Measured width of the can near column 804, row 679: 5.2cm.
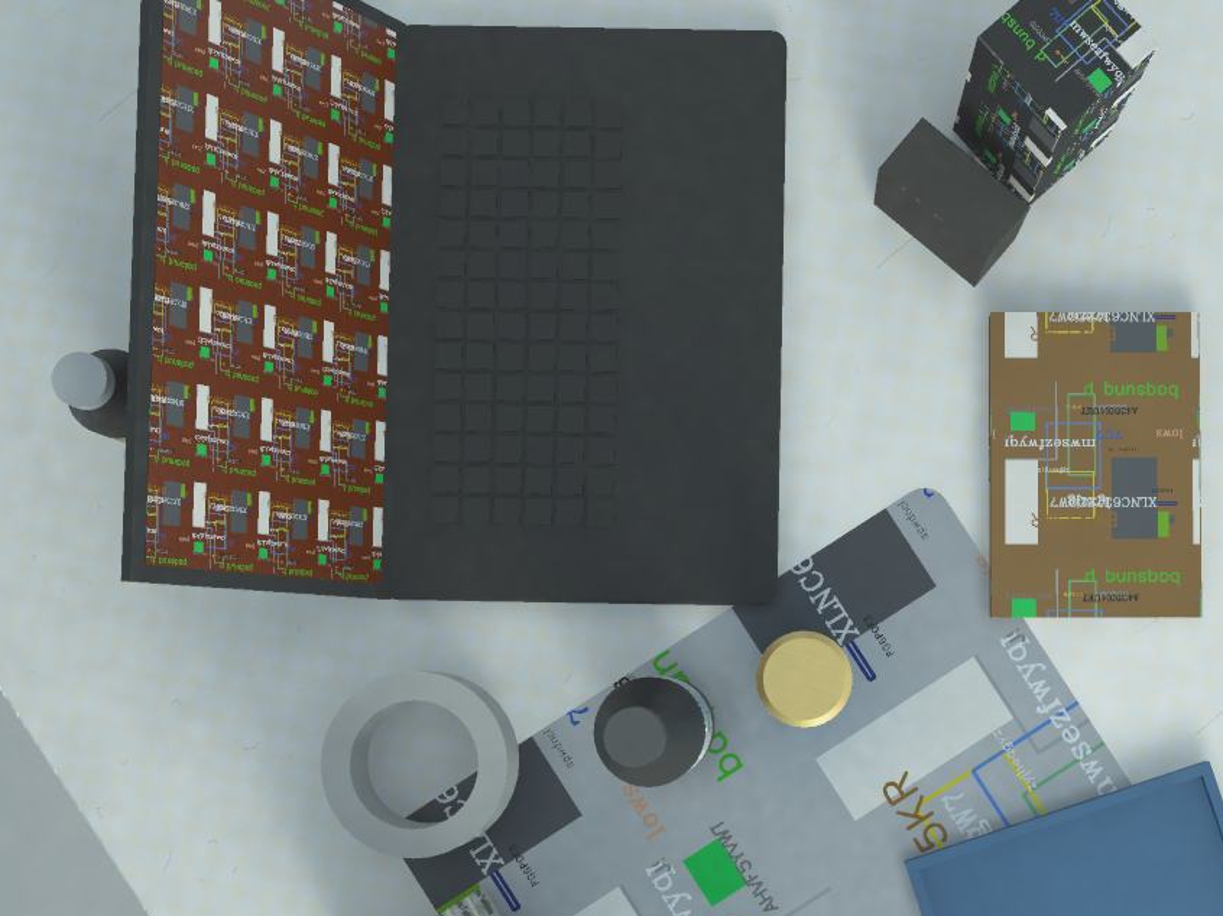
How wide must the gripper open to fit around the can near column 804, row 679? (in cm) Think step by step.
True span = 5.2 cm, as given
Answer: 5.2 cm
